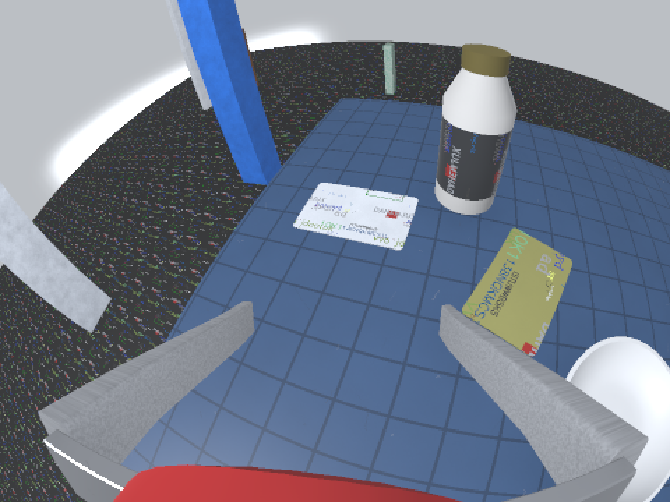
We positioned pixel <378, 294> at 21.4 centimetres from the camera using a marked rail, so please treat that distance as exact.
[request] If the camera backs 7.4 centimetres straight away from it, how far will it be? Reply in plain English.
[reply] Going by the figure you gave, it's 28.8 centimetres.
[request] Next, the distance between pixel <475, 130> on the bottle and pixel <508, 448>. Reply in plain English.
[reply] It comes to 21.4 centimetres.
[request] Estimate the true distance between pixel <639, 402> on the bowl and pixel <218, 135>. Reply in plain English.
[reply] Straight line: 322.9 centimetres.
